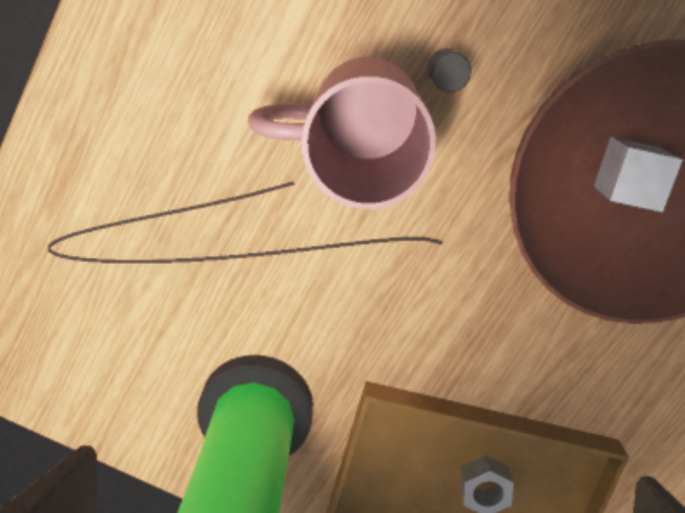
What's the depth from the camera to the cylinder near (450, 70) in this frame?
Its depth is about 0.453 meters.

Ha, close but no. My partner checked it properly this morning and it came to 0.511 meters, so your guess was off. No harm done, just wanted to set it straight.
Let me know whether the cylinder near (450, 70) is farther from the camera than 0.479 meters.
yes

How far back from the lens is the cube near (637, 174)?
It's 0.524 meters away.

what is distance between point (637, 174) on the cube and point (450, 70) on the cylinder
Straight line: 0.158 meters.

